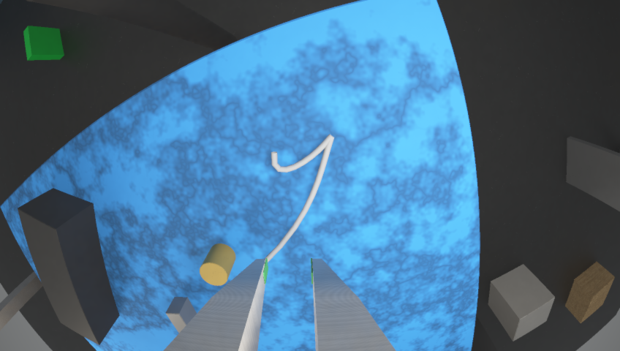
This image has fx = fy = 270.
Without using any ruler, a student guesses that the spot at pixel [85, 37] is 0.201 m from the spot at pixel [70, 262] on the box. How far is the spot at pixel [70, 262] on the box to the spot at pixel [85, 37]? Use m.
~1.445 m
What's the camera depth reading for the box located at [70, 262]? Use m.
~0.215 m
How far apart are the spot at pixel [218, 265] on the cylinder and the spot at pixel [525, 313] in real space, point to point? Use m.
~1.749 m
